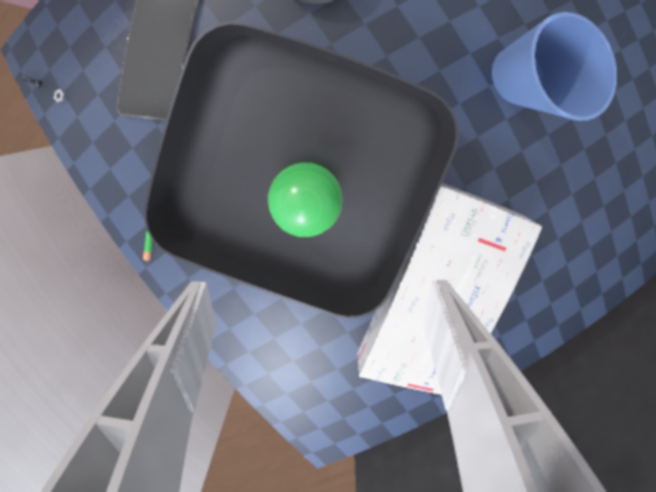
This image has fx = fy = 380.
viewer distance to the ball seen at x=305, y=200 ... 12.2 inches
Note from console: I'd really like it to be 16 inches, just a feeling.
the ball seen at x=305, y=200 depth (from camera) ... 12.2 inches
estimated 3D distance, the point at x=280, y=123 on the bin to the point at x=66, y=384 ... 21 inches
